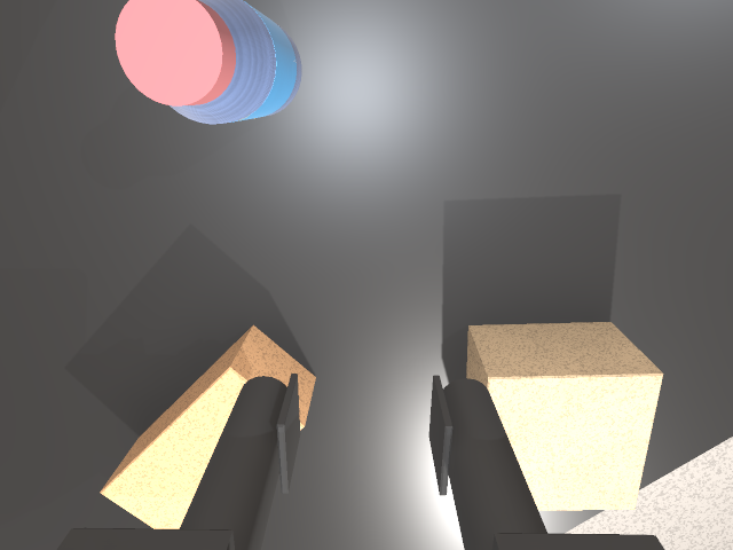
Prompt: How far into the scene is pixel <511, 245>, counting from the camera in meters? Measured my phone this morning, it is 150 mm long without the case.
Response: 0.25m.

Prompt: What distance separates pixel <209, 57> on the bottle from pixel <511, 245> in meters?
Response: 0.175m.

